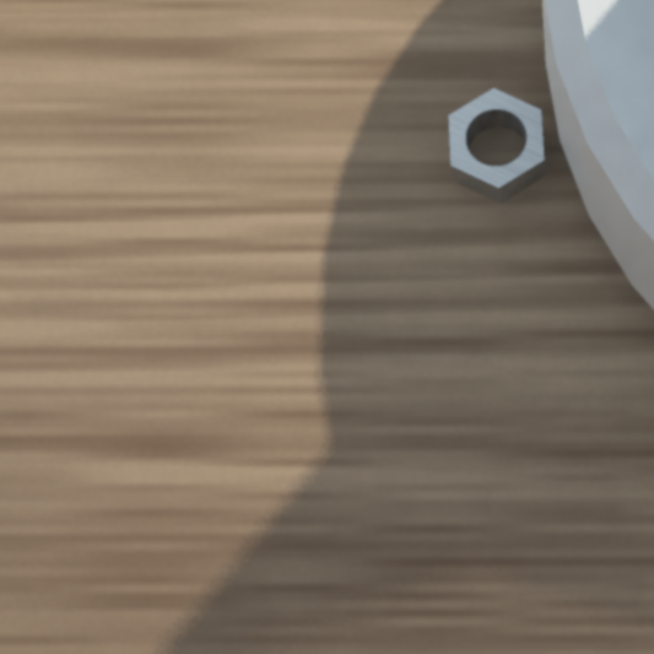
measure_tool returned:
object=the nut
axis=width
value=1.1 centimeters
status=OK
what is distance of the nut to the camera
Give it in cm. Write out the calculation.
True span ≈ 1.1 cm (from the question)
Endpoints: (451, 148), (543, 143)
Apparent span = √((543 - 451)² + (148 - 143)²) = 92 px
Focal length ≈ 2400 px
Depth = focal length · true span / apparent span = 2400 · 1.1 / 92 = 28.7 cm
